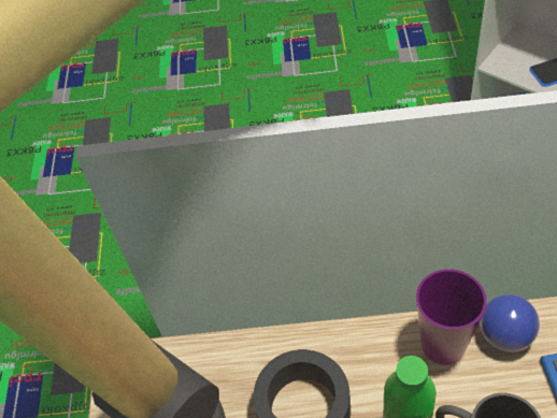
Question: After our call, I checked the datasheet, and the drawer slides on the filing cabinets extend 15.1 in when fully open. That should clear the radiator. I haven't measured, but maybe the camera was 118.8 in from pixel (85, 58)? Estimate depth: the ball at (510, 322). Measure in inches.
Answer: Maybe 33.6 in.

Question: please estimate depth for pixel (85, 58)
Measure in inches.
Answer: Looks like 95.8 in.

